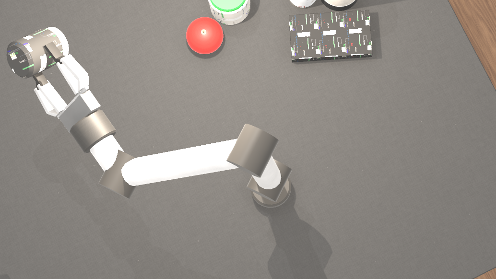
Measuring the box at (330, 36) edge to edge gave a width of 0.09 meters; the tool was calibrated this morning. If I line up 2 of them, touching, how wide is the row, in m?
That would be 0.18 meters.
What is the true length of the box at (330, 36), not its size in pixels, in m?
0.15 meters end to end.
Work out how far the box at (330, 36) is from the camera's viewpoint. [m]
It's 2.52 meters away.
